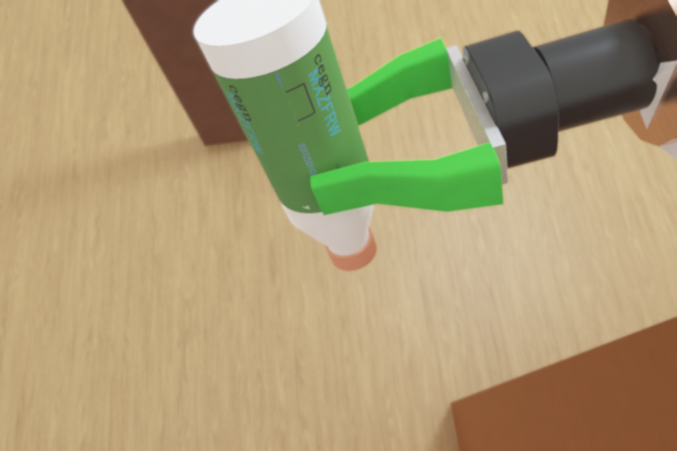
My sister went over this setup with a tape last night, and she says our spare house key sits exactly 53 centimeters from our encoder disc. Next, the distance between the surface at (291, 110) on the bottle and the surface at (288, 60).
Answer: Straight line: 2.2 centimeters.
